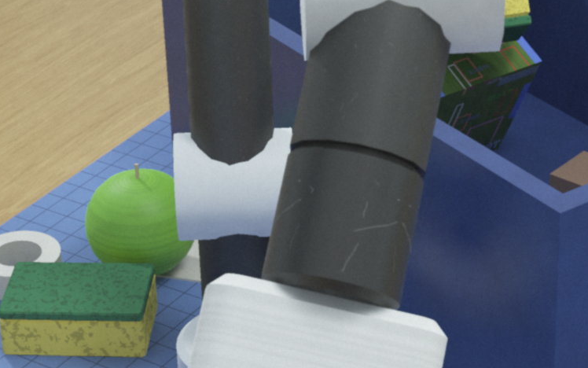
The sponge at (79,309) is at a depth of 1.16 m.
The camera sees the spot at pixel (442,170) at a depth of 1.05 m.
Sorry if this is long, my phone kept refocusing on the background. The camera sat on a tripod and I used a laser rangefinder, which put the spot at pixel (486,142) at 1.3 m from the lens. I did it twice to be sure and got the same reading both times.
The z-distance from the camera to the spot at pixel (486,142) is 1.3 m.
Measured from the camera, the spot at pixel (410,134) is 0.6 m away.
